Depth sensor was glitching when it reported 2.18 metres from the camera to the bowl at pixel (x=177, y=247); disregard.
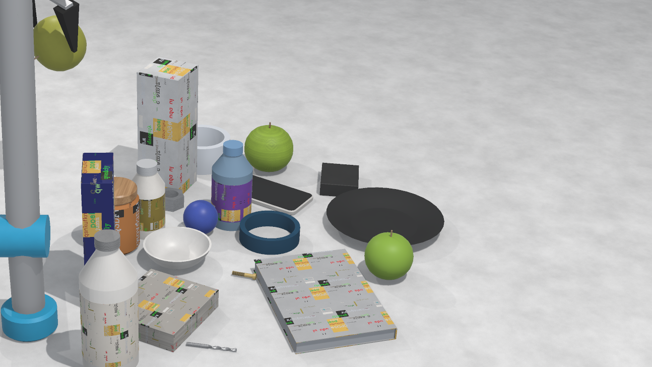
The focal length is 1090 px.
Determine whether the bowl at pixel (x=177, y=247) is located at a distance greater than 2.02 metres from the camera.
No.

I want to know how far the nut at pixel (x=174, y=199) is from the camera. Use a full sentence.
The z-distance from the camera to the nut at pixel (x=174, y=199) is 1.7 metres.

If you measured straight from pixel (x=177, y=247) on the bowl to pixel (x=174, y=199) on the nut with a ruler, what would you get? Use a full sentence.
The distance from pixel (x=177, y=247) on the bowl to pixel (x=174, y=199) on the nut is 0.12 metres.

